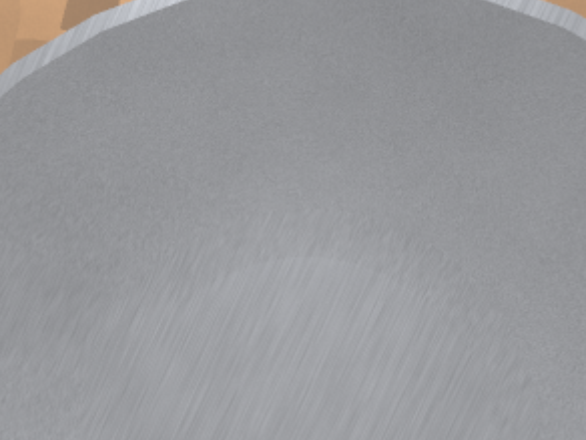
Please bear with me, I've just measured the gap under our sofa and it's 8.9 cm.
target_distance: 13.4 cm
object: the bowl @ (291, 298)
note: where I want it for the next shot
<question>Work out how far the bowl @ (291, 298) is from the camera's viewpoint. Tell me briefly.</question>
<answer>The bowl @ (291, 298) has a depth from the camera of 15.7 cm.</answer>
